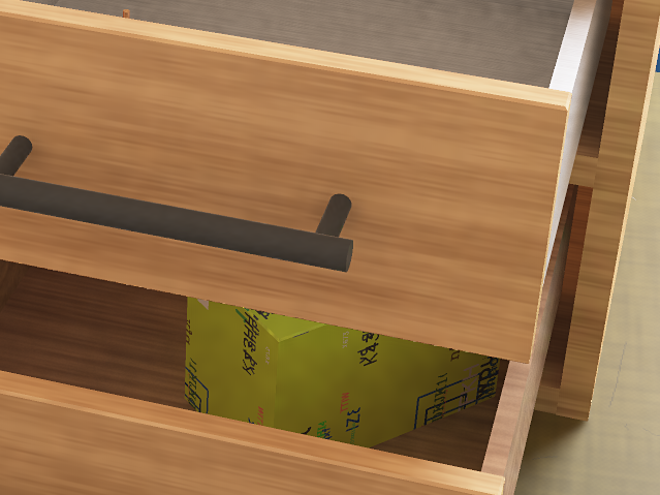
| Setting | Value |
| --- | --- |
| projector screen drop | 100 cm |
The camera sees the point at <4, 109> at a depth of 66.6 cm.
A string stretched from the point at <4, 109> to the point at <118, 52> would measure 5.2 cm.
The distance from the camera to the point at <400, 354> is 79.6 cm.
